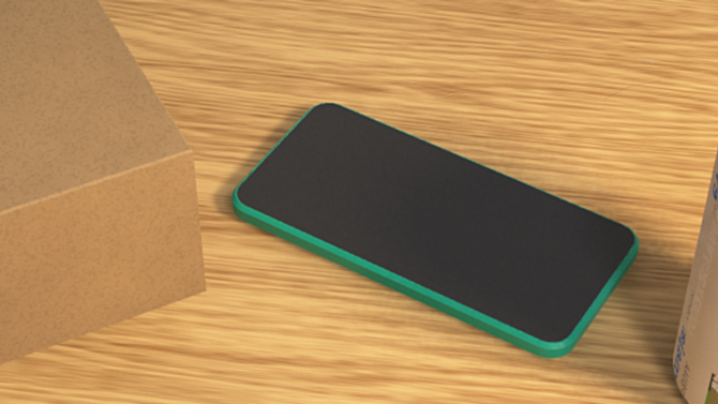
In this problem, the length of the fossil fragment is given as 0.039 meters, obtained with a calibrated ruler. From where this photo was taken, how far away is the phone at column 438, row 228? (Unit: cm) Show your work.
Physical size ≈ 14.7 cm
Edges: (272, 148), (605, 301)
Apparent size = √((605 - 272)² + (301 - 148)²) = 366 px
Focal length ≈ 1750 px
Distance = focal length · physical size / apparent size = 1750 · 14.7 / 366 = 70.3 cm
